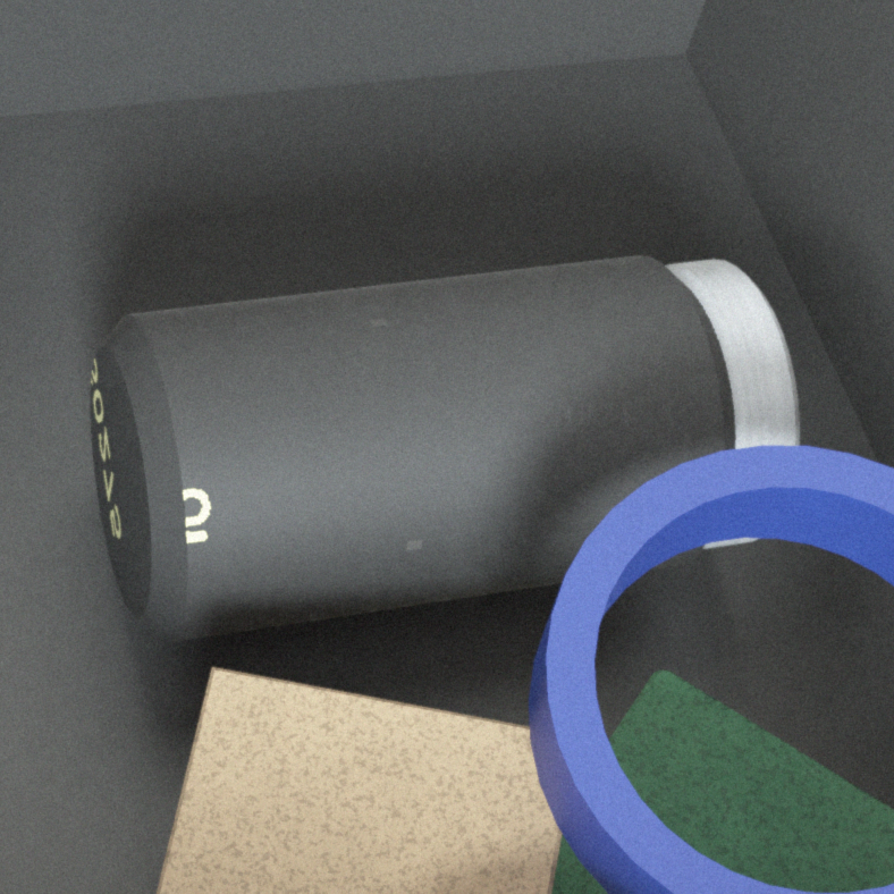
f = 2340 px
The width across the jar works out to 6.8 cm.
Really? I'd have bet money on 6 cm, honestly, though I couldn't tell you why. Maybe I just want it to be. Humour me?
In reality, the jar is 6.8 cm wide.
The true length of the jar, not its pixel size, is 15.1 cm.
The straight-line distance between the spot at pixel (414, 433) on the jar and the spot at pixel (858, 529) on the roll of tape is 9 cm.
